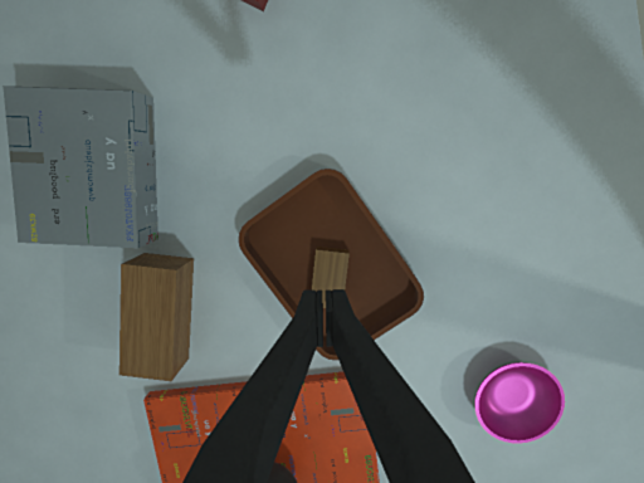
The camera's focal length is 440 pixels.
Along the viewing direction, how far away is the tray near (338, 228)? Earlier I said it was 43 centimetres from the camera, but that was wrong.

40.6 centimetres

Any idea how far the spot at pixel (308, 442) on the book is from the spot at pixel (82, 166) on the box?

33.1 centimetres

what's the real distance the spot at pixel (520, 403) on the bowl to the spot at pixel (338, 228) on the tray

25 centimetres

